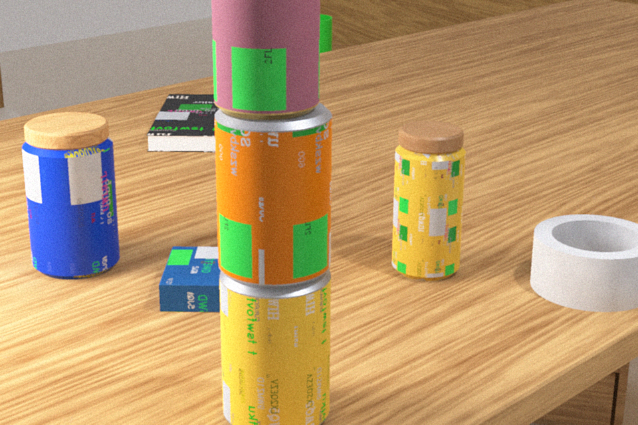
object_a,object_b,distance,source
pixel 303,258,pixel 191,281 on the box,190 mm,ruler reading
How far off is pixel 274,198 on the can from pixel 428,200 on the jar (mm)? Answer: 234
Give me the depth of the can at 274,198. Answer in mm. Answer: 538
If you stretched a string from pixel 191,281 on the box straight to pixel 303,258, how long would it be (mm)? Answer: 190
